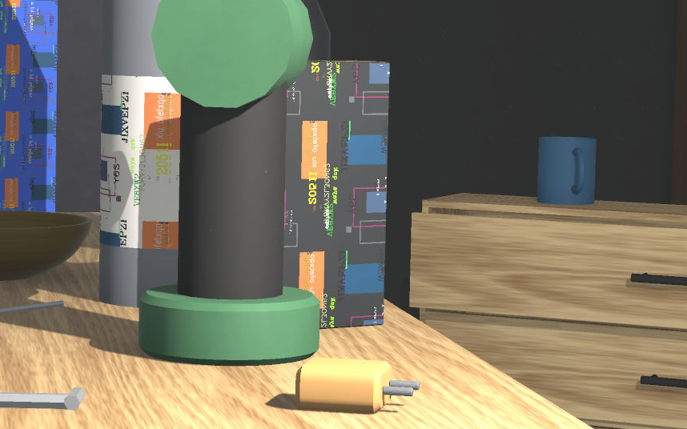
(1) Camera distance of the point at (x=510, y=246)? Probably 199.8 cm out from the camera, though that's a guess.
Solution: 280.8 cm from the camera.
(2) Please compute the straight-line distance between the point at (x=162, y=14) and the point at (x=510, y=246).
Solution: approx 167.9 cm
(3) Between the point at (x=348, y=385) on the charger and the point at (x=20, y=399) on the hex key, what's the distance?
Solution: It's about 16.1 cm.
